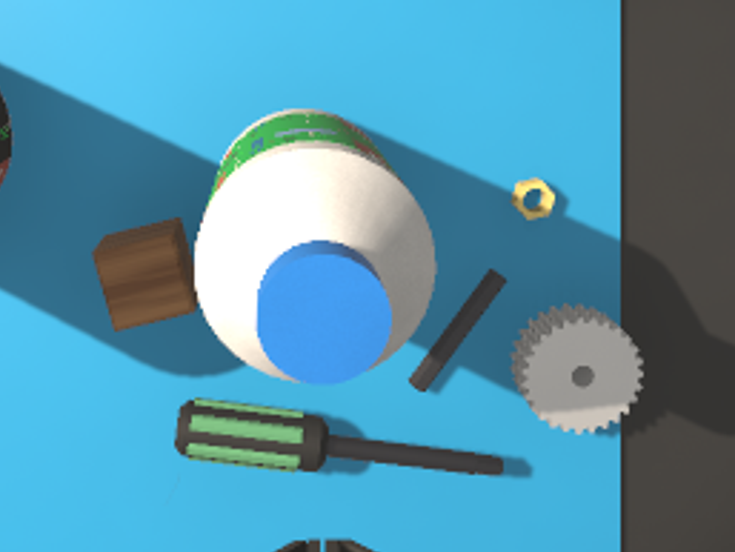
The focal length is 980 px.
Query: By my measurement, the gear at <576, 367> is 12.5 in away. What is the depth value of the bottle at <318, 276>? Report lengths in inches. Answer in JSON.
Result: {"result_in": 7.4}
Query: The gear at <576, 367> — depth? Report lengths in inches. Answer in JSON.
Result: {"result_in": 12.5}
